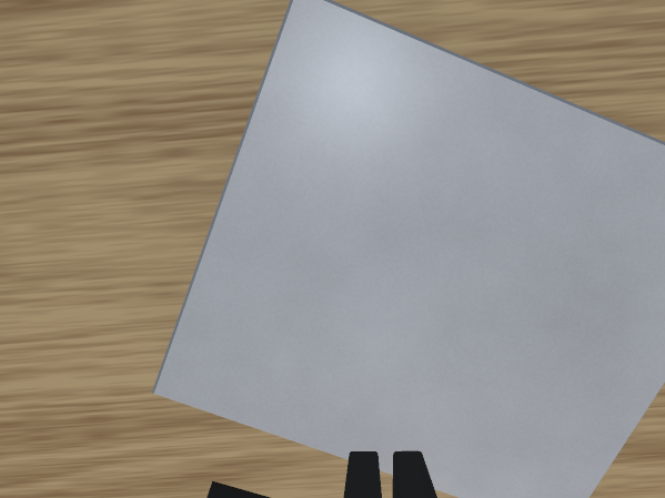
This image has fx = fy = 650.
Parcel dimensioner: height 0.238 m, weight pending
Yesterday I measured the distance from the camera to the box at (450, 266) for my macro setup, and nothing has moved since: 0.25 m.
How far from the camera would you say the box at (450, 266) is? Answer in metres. 0.25
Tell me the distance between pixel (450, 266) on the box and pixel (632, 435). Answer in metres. 0.157
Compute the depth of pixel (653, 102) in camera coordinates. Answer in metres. 0.275
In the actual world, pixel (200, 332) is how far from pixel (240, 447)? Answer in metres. 0.099
